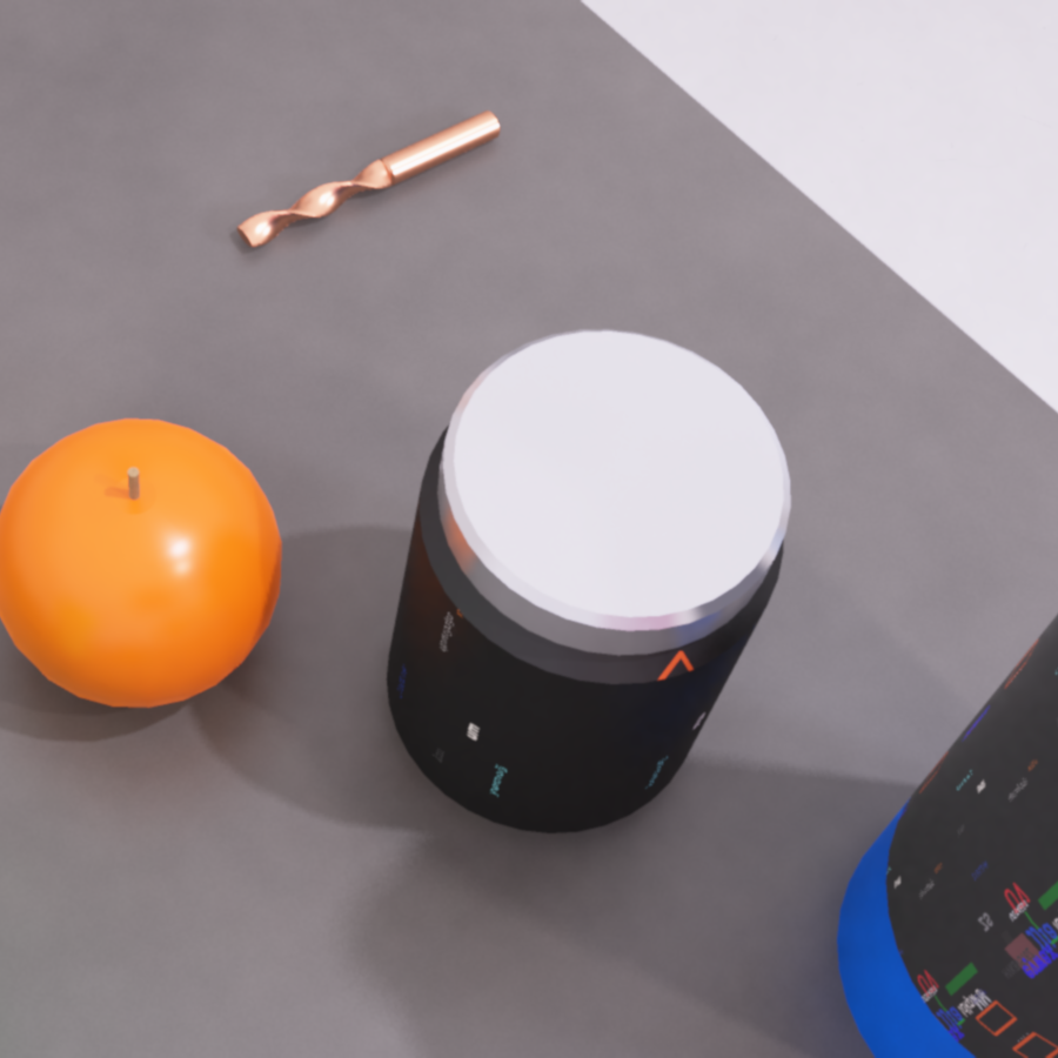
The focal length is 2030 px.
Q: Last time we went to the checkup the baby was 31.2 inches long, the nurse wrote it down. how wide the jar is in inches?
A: 3 inches.
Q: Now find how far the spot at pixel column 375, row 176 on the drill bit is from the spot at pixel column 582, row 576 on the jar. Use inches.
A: 8.4 inches.
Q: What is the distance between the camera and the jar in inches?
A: 15.9 inches.
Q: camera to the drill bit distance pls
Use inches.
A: 22.9 inches.
